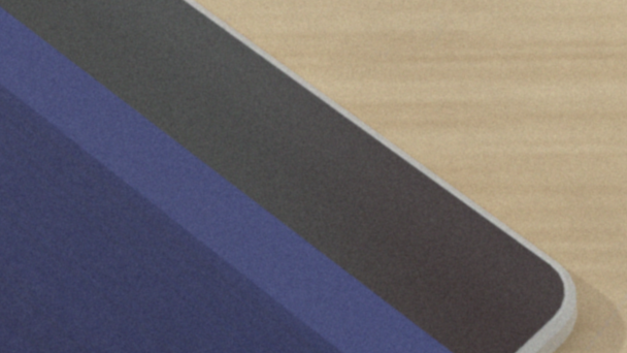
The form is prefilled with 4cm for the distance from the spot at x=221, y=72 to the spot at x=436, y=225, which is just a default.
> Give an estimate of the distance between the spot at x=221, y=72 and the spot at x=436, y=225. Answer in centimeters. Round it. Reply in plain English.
The distance is about 6cm.
